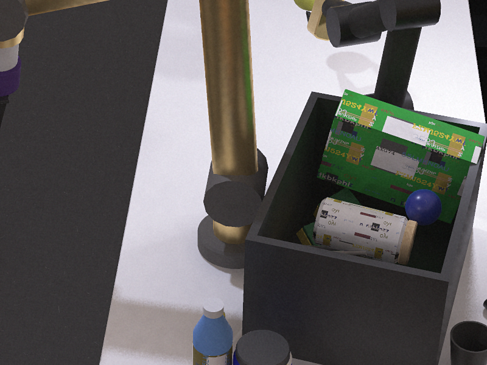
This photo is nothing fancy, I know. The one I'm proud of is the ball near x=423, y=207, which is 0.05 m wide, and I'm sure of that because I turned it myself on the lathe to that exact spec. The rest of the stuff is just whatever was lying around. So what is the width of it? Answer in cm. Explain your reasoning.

Actual span = 5.0 cm, as given
There's nothing to calculate: the width is 5.0 cm.
